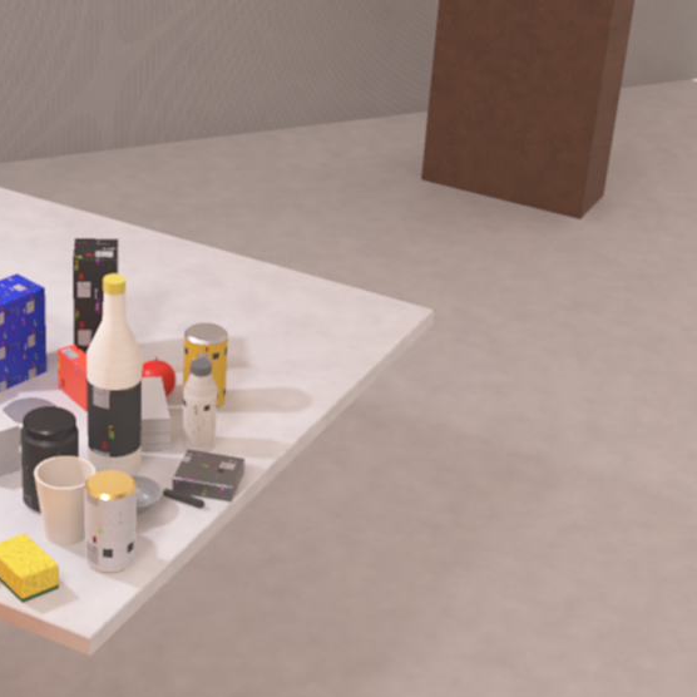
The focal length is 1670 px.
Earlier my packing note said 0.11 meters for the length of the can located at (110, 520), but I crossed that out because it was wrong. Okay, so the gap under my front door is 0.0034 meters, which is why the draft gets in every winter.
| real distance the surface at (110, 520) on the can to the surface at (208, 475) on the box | 0.25 meters |
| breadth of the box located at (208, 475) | 0.09 meters |
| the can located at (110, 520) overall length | 0.13 meters |
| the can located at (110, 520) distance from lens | 2.14 meters |
